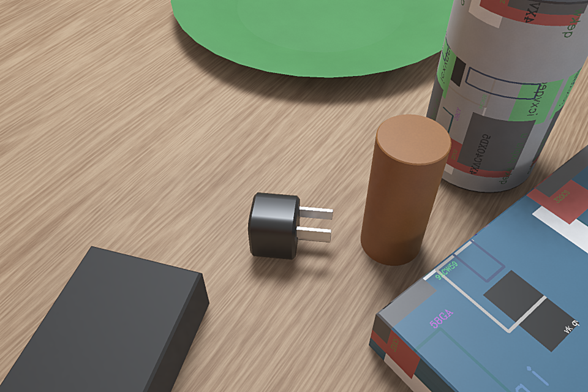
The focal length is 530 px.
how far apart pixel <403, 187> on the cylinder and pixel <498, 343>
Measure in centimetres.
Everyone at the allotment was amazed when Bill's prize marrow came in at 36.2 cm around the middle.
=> 7.2
